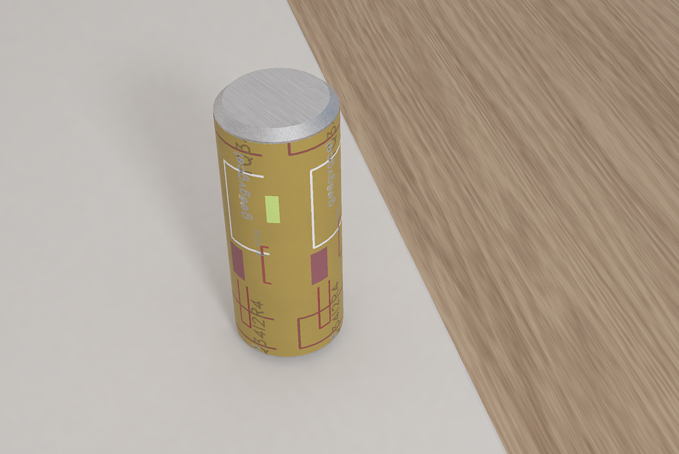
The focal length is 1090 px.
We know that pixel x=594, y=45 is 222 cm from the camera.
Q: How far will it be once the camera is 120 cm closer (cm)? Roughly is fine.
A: 102 cm
